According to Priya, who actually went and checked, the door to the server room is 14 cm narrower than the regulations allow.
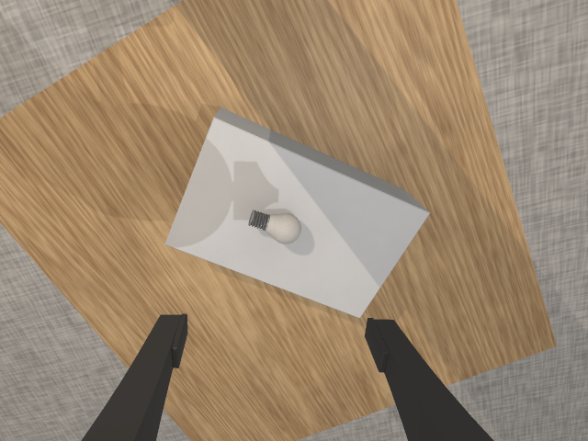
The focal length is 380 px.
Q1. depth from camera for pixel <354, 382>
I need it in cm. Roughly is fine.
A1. That's 41 cm.

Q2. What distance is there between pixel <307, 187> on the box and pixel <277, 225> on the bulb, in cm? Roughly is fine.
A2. That's roughly 3 cm.

